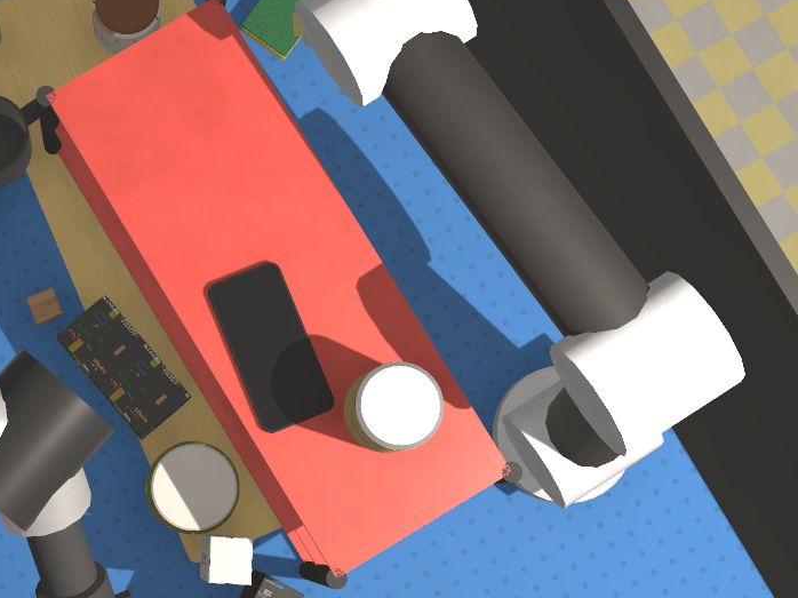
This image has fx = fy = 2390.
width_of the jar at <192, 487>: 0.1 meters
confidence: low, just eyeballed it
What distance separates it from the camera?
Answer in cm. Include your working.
True span: about 8.9 cm
Opposite edges: (145, 487), (239, 487)
Span in the image = 239 - 145 = 94 px
Distance = focal length * true span / span in the image = 2390 * 8.9 / 94 = 226.3 cm
